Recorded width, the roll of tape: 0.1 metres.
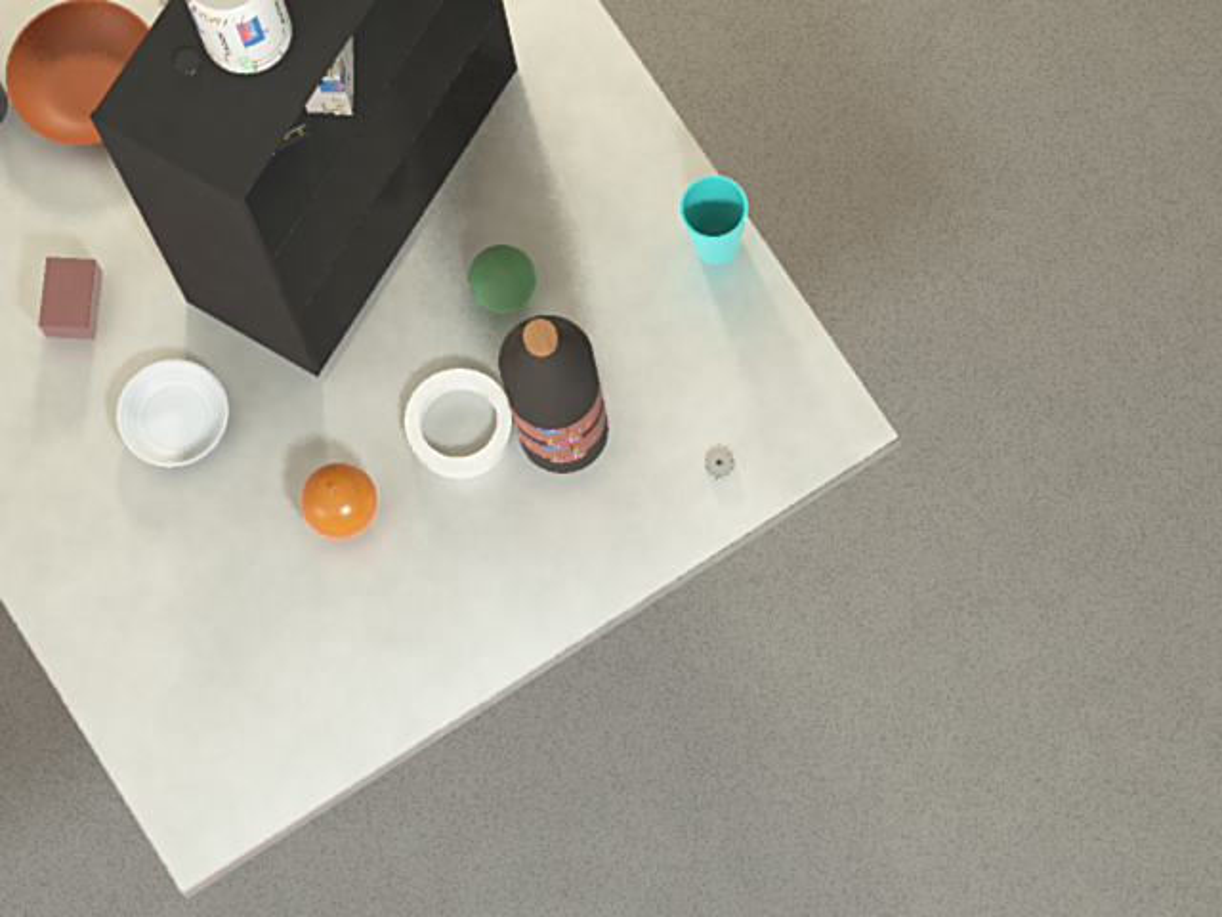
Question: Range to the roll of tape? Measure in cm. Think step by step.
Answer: Physical size = 10.0 cm (your figure)
Endpoints: (405, 423), (512, 423)
Apparent size = 512 - 405 = 107 px
Focal length ≈ 3990 px
Depth = focal length × physical size / apparent size = 3990 × 10.0 / 107 = 372.9 cm
